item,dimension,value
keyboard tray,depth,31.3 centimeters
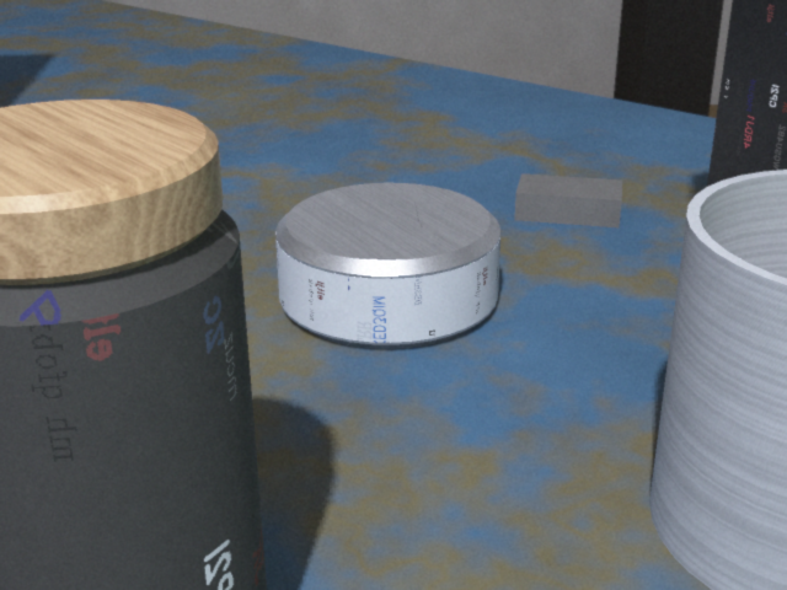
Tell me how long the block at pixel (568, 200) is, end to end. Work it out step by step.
Distance ≈ 47.1 cm
Endpoints: (515, 196), (620, 203)
Size in pixels = √((620 − 515)² + (203 − 196)²) = 105 px
Focal length ≈ 1040 px
Physical size = distance × size in pixels ÷ focal length = 47.1 × 105 ÷ 1040 = 4.8 cm
